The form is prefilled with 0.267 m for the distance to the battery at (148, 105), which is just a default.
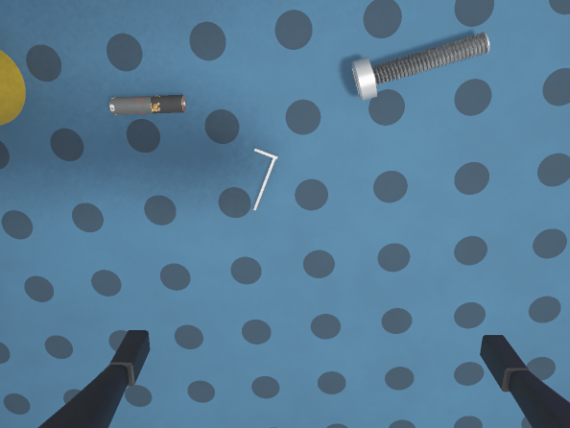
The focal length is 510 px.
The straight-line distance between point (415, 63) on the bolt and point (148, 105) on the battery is 0.155 m.
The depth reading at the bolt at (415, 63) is 0.281 m.
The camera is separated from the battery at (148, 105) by 0.3 m.
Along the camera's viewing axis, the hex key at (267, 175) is 0.321 m out.
